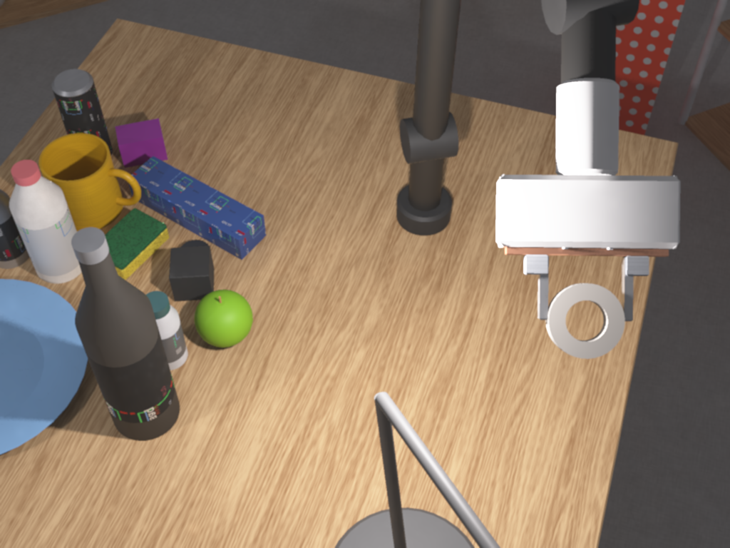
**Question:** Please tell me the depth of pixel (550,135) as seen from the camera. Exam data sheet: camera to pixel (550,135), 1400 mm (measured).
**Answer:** 1400 mm.

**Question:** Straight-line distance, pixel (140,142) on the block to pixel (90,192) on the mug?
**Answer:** 128 mm.

